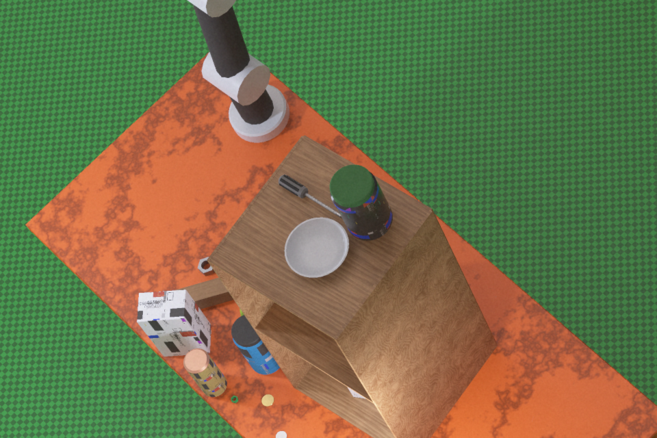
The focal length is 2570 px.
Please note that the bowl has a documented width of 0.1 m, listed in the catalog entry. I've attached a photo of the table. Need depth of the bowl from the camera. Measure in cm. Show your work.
True span ≈ 10.0 cm (as stated)
Endpoints: (285, 247), (348, 247)
Span in the image = 348 - 285 = 63 px
Depth = focal length * true span / span in the image = 2570 * 10.0 / 63 = 407.9 cm
